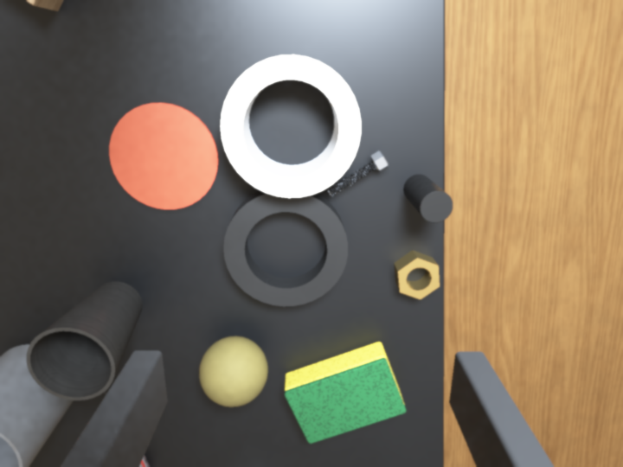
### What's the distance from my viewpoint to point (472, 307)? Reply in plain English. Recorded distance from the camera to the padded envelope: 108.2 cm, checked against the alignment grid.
Measured from the camera, point (472, 307) is 119.8 cm away.

